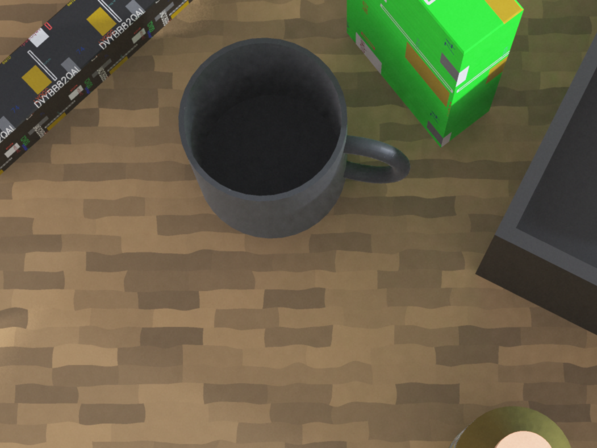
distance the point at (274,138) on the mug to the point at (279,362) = 13 cm
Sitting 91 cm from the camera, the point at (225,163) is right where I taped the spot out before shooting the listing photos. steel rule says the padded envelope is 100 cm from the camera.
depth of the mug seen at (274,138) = 91 cm
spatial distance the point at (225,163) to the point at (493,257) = 18 cm
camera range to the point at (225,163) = 91 cm
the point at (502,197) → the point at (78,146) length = 26 cm
